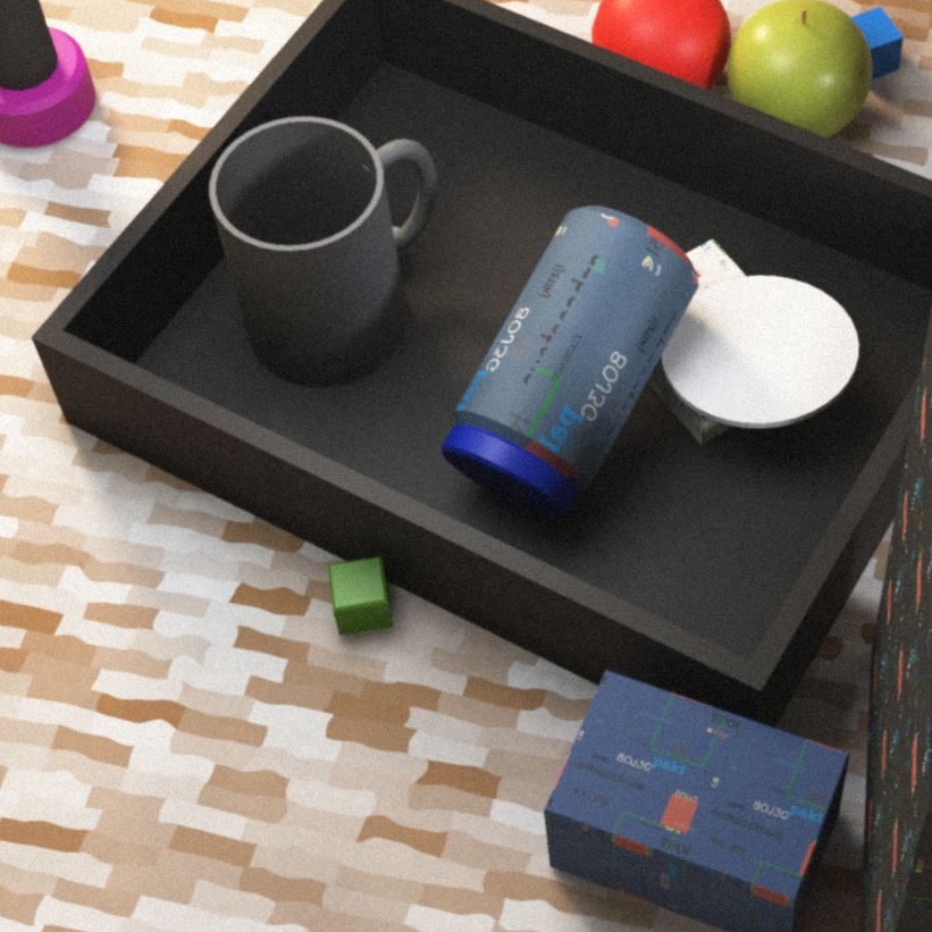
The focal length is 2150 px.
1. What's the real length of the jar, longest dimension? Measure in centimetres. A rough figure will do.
15
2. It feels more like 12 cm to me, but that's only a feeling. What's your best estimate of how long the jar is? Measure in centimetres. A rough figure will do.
15
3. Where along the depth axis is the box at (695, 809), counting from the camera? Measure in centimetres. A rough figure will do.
93
